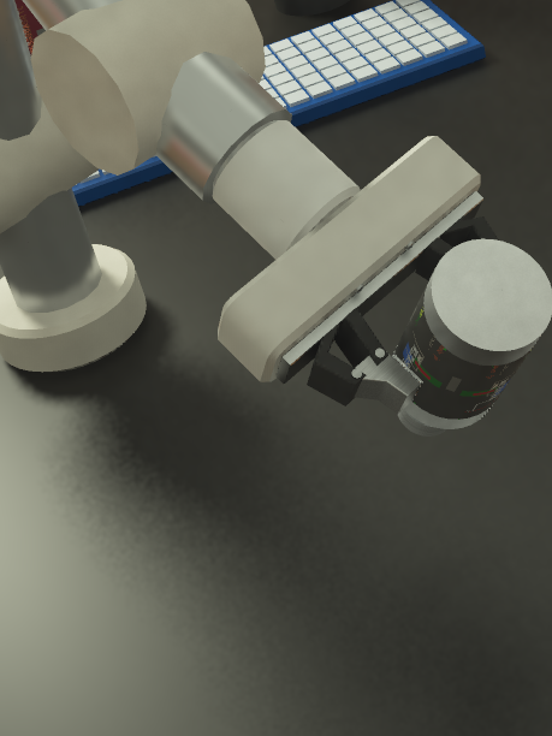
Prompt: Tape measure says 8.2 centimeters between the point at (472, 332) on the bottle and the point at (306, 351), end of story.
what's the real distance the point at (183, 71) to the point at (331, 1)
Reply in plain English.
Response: 63 centimeters

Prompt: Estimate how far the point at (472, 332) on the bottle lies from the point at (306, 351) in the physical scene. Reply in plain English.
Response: 8.2 centimeters, as you mentioned.

